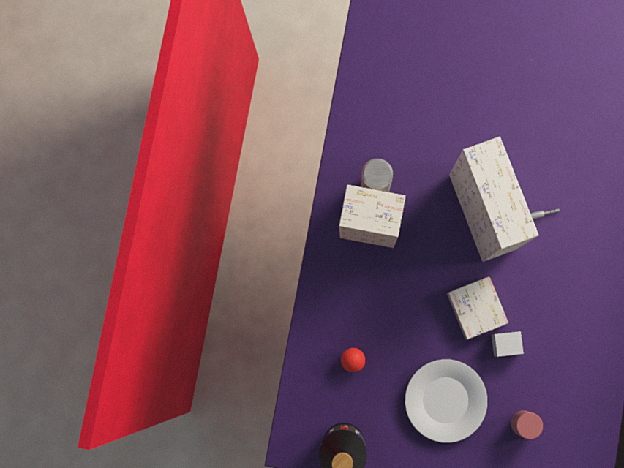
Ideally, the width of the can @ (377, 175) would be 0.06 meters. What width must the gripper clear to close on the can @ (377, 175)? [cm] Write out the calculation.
Distance from the camera ~ 162.0 cm
Edges: (362, 171), (392, 177)
Span in pixels = sqrt((392 - 362)**2 + (177 - 171)**2) = 31 px
Focal length ~ 960 px
Actual span = distance from the camera * span in pixels / focal length = 162.0 * 31 / 960 = 5.2 cm
